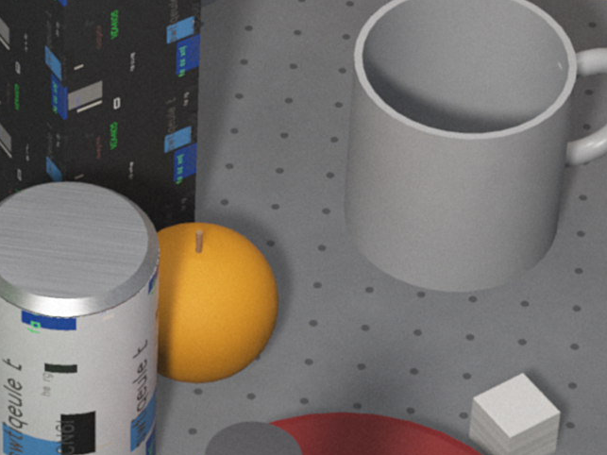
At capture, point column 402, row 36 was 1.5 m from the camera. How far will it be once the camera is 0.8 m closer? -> 0.7 m
